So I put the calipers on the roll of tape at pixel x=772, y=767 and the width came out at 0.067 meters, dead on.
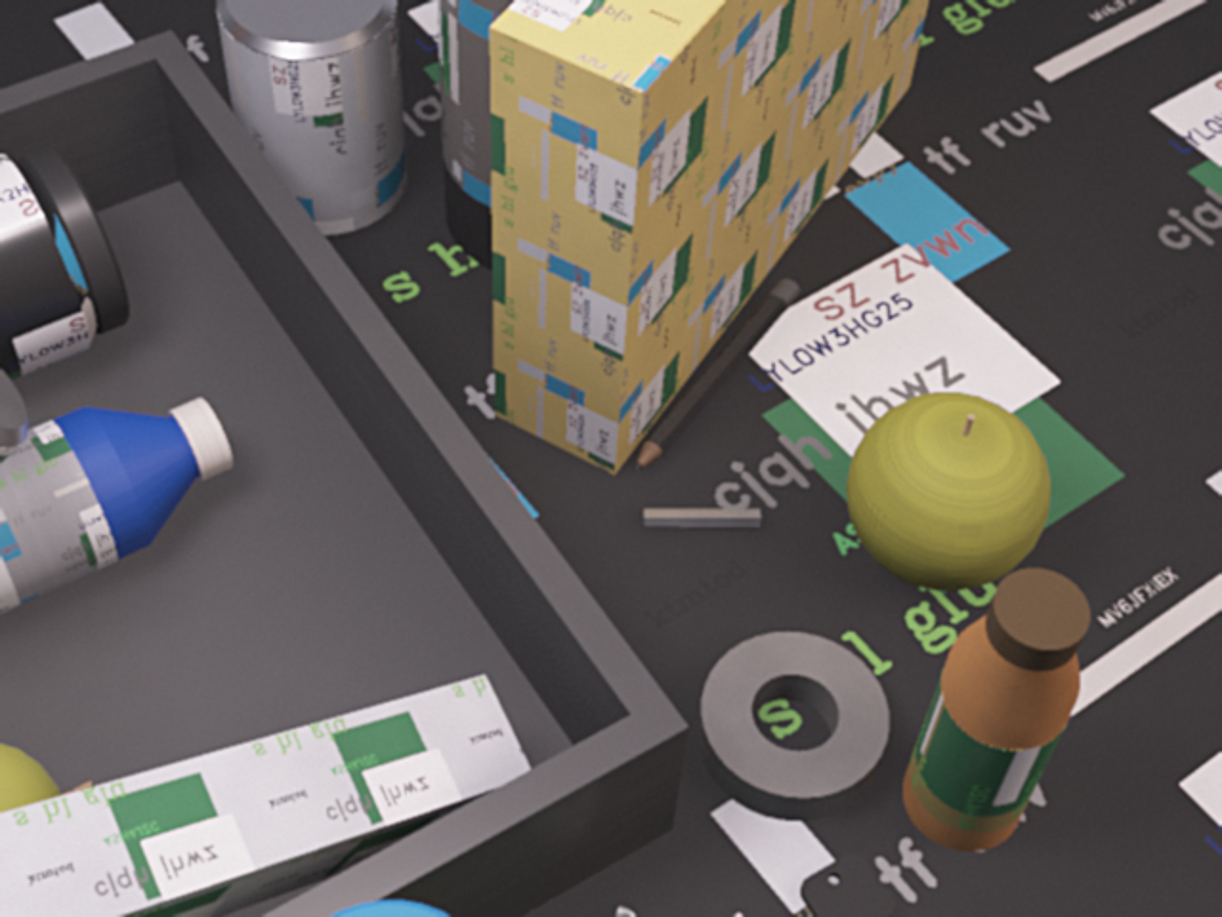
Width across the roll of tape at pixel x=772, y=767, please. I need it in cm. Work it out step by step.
Real span: about 6.7 cm (from the question)
So the width is 6.7 cm.
